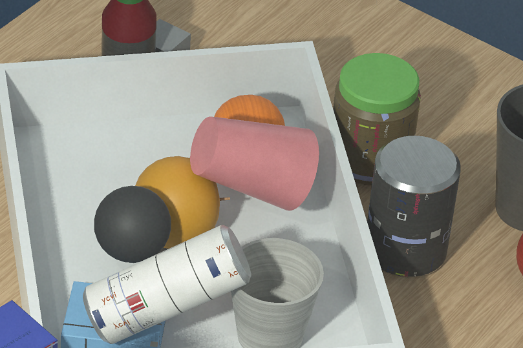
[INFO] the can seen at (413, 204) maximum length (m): 0.13
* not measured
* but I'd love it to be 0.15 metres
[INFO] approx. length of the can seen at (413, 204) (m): 0.13
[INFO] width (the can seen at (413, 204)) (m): 0.07
